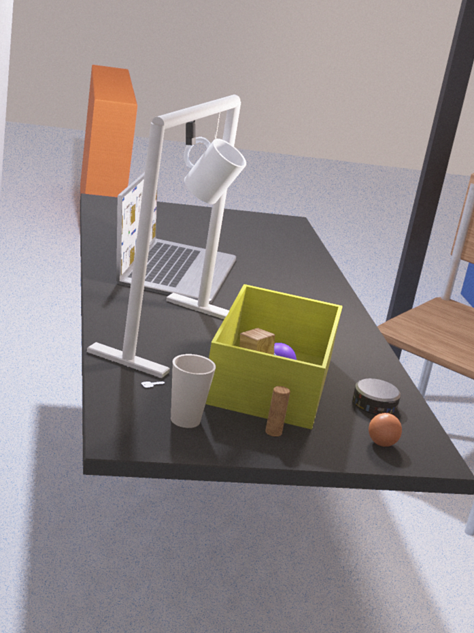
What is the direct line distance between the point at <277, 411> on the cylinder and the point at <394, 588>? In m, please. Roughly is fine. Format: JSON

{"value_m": 1}

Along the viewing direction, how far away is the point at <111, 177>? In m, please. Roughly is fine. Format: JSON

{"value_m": 4.2}

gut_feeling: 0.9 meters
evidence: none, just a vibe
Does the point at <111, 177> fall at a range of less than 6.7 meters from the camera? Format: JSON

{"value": true}

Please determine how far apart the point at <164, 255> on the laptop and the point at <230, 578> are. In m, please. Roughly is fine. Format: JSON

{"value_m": 0.8}

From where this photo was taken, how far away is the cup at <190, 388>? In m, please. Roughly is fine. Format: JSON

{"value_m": 1.6}

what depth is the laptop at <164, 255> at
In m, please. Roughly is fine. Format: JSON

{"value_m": 2.4}

